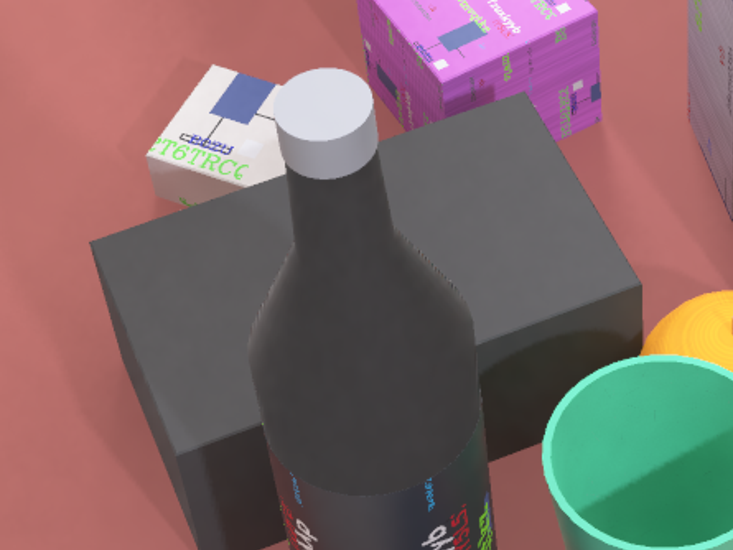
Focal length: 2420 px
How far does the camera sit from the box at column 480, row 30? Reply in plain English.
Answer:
About 106 cm.
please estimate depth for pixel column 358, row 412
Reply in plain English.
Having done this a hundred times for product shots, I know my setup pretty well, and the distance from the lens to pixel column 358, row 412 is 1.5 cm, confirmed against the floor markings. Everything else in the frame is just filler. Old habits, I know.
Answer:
1.5 cm can't be right. It looks like about 78.5 cm.
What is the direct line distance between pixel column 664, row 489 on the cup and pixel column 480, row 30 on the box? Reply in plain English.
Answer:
Approximately 23.6 cm.
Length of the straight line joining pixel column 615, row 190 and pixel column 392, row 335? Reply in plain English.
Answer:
That's roughly 33.5 cm.
